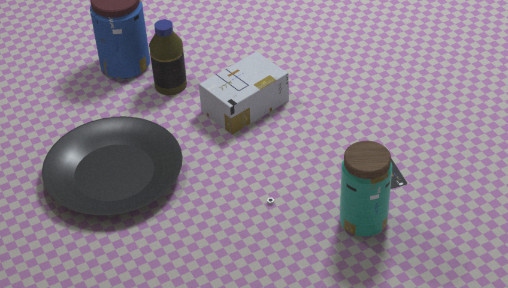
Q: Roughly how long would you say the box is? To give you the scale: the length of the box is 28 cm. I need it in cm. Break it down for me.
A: Real size = 28.0 cm (from the question)
So the length is 28.0 cm.
